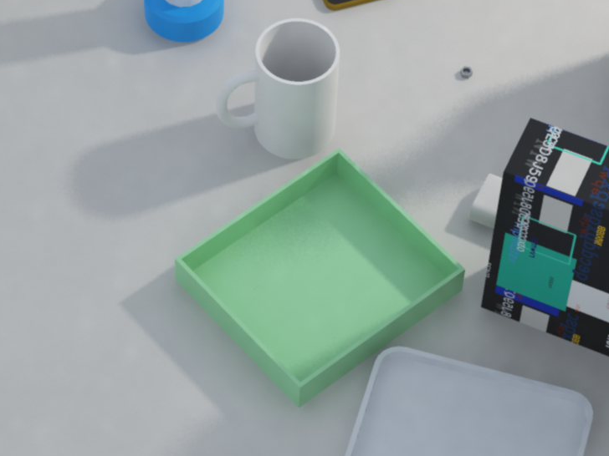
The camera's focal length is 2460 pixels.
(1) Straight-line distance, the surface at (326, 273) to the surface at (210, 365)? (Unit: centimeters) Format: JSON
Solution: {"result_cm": 13}
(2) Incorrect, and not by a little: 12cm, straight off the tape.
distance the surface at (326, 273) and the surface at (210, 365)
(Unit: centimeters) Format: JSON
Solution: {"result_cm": 12}
